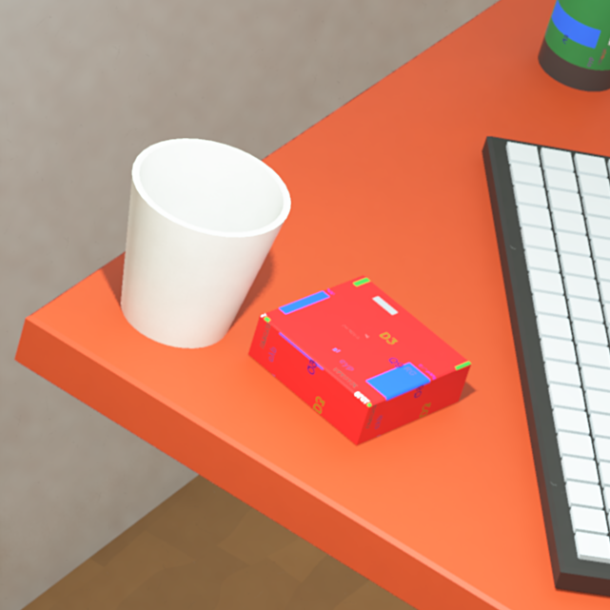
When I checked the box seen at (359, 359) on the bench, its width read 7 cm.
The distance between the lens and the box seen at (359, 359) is 173 cm.
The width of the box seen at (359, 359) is 7 cm.
